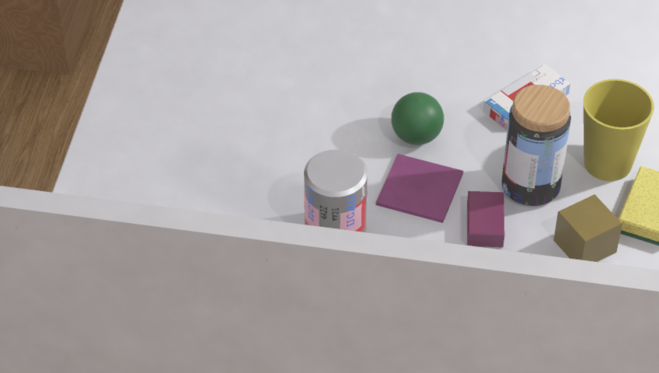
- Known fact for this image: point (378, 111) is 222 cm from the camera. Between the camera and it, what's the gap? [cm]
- 222 cm
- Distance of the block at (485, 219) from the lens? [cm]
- 206 cm
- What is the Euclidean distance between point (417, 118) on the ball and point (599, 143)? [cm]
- 23 cm
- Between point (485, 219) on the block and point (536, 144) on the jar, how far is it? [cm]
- 12 cm
